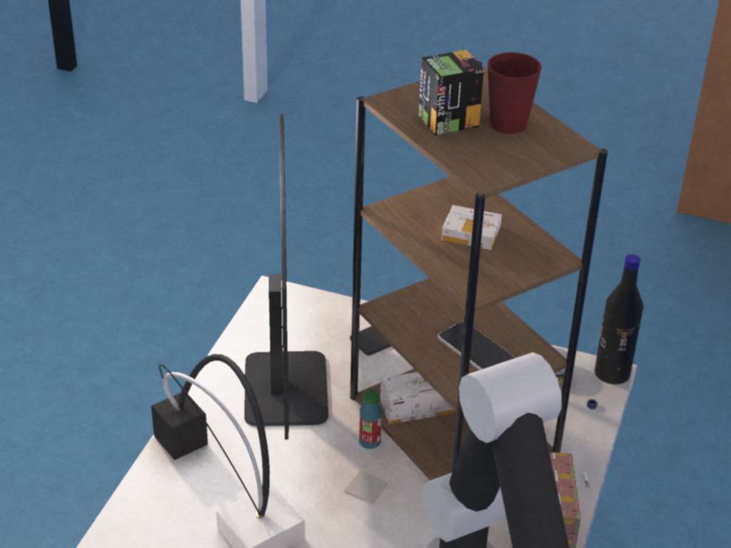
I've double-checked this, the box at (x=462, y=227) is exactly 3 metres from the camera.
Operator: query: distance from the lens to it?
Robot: From what you told me, 3 metres.
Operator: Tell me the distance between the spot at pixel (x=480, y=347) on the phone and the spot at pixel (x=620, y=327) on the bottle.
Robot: I get 0.46 metres.
